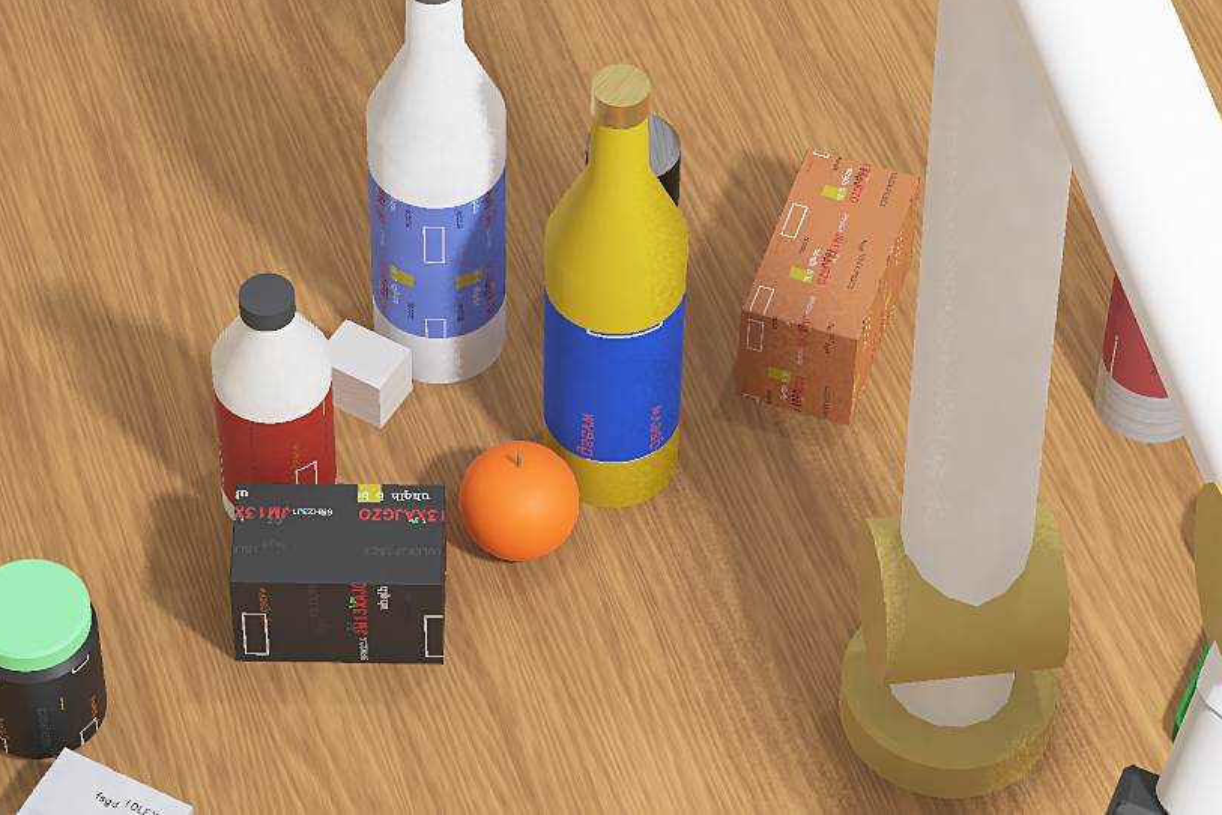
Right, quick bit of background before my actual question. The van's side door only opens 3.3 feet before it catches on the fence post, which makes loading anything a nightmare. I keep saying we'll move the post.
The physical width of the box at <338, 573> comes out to 0.4 feet.
